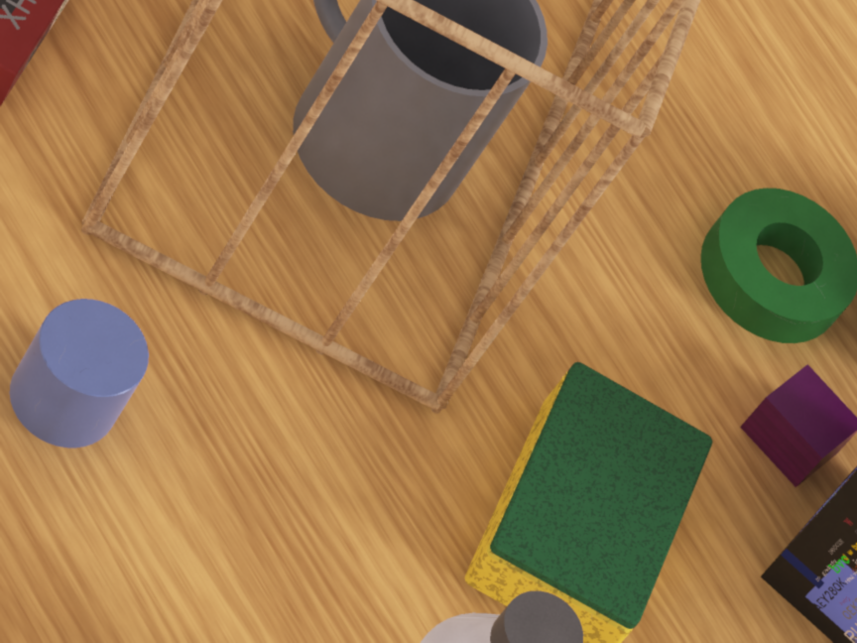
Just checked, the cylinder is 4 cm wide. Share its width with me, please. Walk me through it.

Actual size ≈ 4.0 cm, as given
There's nothing to calculate: the width is 4.0 cm.
